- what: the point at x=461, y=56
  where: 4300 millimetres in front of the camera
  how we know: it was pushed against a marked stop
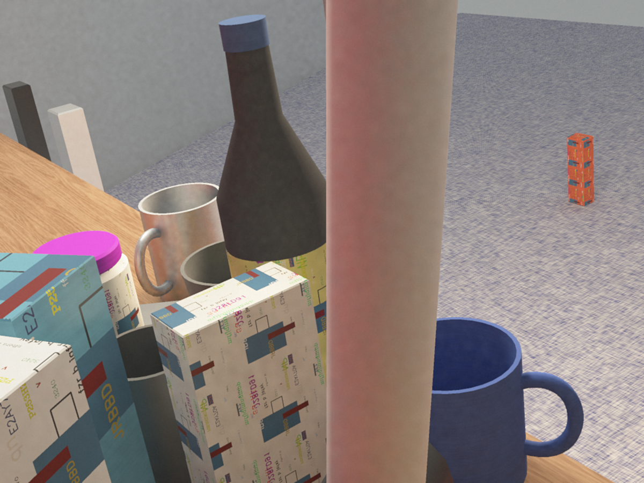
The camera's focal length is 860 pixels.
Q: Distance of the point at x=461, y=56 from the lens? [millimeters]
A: 4300 millimetres
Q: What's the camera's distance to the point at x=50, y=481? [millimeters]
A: 286 millimetres
